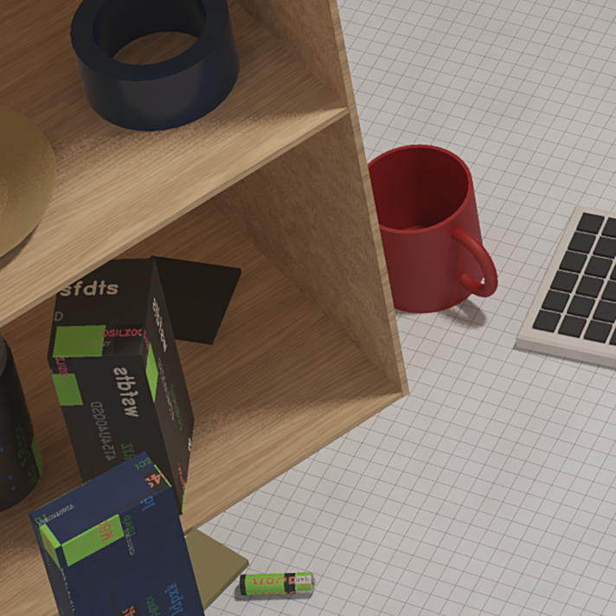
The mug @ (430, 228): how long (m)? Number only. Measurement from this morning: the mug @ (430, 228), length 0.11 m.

0.11

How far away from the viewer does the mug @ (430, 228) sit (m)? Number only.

2.71

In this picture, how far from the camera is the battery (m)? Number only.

2.63

